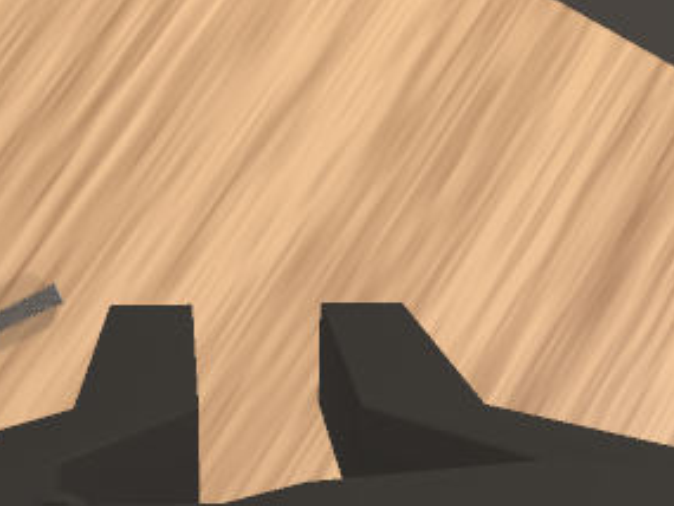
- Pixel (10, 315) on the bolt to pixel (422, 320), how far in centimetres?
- about 10.7 cm
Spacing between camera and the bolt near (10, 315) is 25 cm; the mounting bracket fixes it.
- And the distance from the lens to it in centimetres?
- 25 cm
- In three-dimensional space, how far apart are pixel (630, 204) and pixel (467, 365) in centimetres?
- about 6.6 cm
